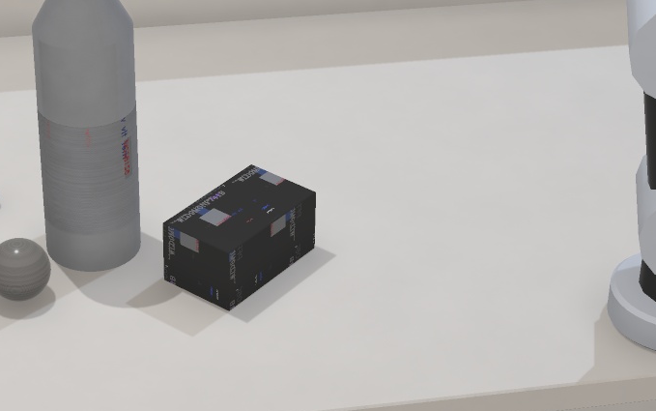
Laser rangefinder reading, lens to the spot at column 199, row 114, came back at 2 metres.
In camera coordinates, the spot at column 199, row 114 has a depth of 2 metres.
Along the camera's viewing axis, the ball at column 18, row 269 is 1.68 metres out.
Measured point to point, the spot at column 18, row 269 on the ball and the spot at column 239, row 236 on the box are 0.2 metres apart.
